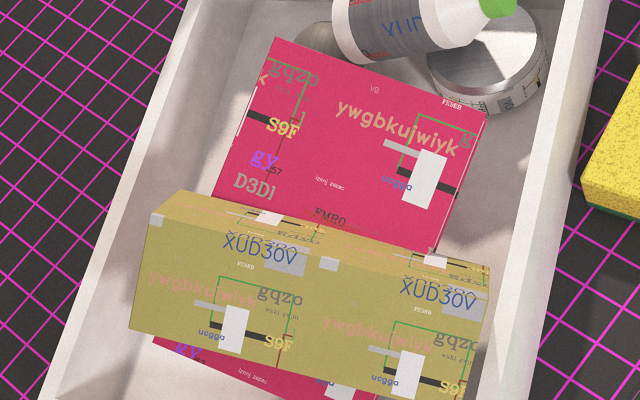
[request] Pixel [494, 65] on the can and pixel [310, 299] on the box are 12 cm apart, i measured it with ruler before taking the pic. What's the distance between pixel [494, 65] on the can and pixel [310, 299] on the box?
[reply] 12 cm
